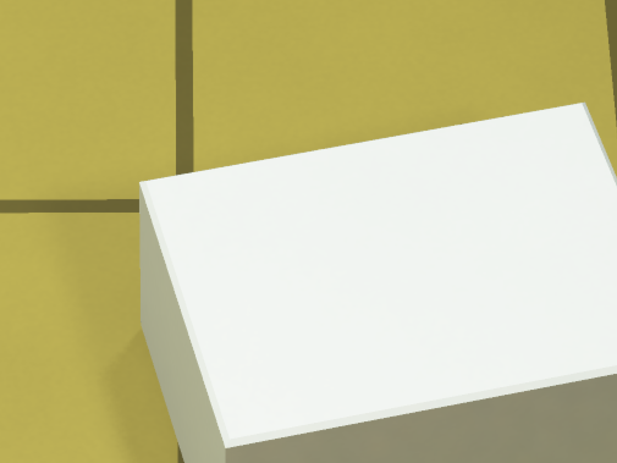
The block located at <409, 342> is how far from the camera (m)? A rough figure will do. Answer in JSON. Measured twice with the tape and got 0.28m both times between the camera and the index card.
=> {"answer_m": 0.43}
